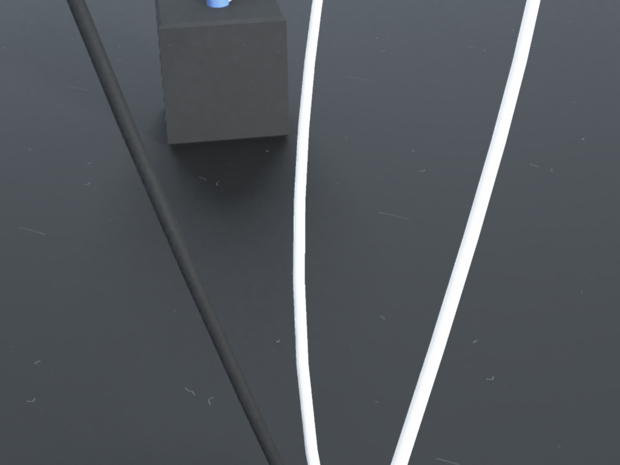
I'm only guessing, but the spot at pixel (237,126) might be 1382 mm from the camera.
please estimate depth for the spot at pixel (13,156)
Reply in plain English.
The z-distance from the camera to the spot at pixel (13,156) is 598 mm.
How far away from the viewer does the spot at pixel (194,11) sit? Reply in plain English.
The z-distance from the camera to the spot at pixel (194,11) is 587 mm.
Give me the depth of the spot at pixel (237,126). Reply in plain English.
The range from the camera to the spot at pixel (237,126) is 606 mm.
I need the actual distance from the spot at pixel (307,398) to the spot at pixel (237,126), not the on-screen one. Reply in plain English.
Measured in 3D, the distance from the spot at pixel (307,398) to the spot at pixel (237,126) is 341 mm.
